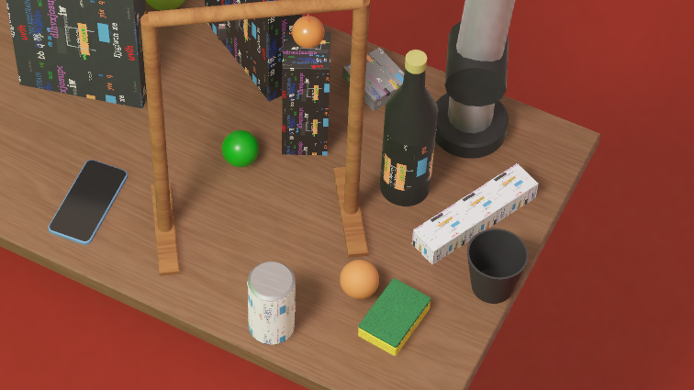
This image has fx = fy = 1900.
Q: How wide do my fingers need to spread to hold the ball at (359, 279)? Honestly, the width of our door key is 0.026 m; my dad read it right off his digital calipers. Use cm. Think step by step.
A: Distance from the camera ≈ 270.9 cm
Endpoints: (340, 279), (378, 279)
Size in pixels = 378 − 340 = 38 px
True size = distance from the camera × size in pixels ÷ focal length = 270.9 × 38 ÷ 1900 = 5.4 cm
